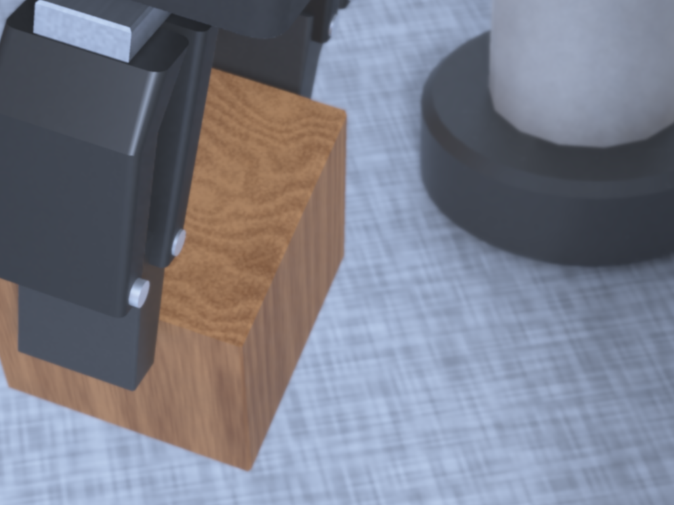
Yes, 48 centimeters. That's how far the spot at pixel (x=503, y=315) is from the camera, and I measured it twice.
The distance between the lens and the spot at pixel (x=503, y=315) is 48 centimeters.
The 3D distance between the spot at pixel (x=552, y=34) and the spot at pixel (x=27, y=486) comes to 16 centimeters.
